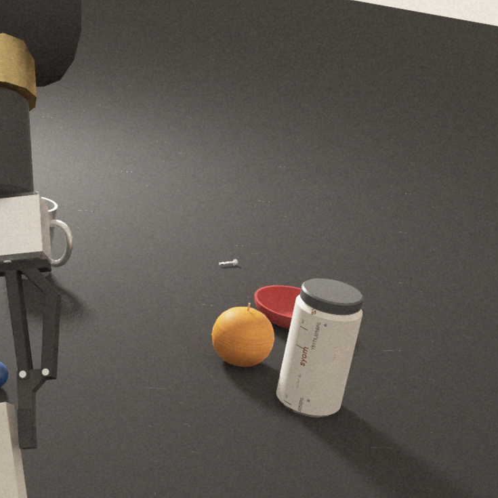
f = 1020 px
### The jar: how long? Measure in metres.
0.158 metres

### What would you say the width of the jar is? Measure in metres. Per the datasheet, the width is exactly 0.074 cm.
I think there's been a mix-up: it looks like 0.074 metres, not 0.074 cm.

